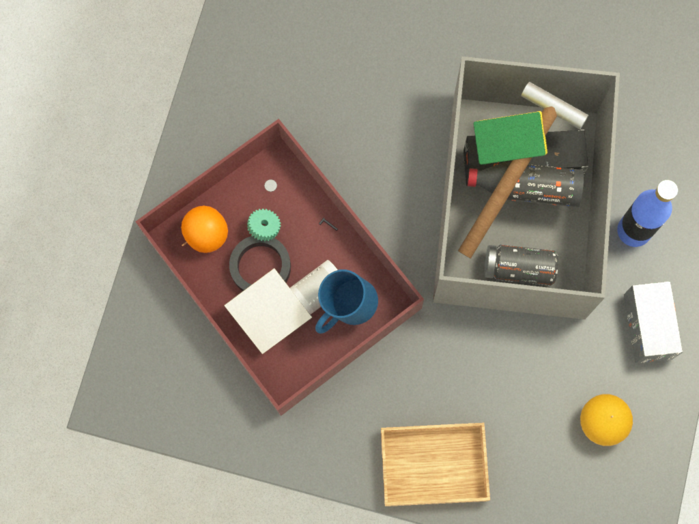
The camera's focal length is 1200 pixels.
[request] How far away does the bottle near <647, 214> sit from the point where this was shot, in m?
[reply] approx. 1.92m
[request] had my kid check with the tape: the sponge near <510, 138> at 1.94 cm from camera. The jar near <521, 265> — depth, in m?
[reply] approx. 2m
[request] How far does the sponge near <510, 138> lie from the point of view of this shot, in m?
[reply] That 1.94 cm doesn't fit this picture. I'd estimate 1.94m.
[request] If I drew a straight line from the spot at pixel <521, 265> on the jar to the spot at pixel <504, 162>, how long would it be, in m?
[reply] approx. 0.17m
